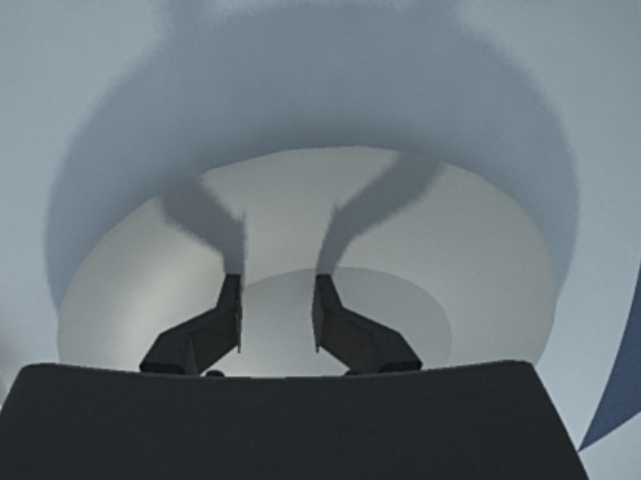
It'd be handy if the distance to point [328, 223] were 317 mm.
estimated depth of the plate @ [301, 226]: 119 mm
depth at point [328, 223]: 120 mm
